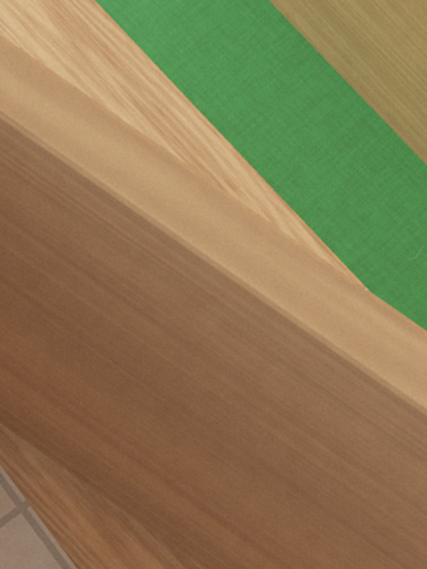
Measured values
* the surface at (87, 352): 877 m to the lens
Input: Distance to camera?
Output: I think there's been a mix-up: it looks like 877 millimetres, not 877 m.
